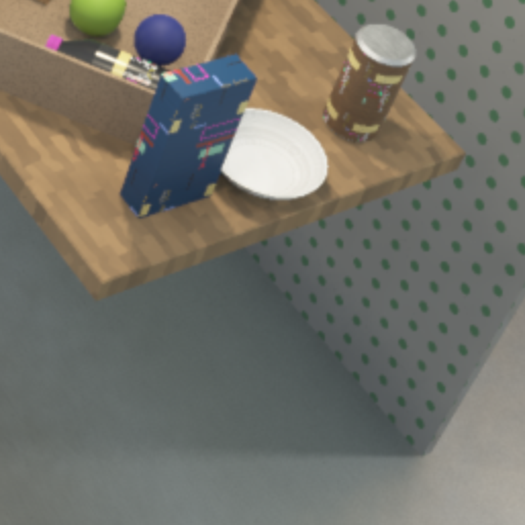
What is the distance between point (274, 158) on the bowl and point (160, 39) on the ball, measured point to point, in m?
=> 0.18 m
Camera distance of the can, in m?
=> 1.83 m
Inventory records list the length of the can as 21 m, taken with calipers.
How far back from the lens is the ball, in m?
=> 1.82 m
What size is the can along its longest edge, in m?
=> 21 m can't be right. It looks like about 0.13 m.
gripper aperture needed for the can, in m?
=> 0.06 m
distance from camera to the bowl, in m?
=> 1.83 m
